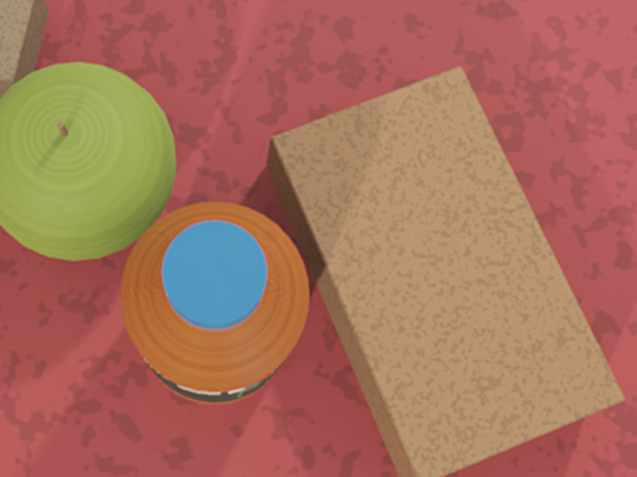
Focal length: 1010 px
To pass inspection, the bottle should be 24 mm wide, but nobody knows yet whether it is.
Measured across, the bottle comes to 60 mm.
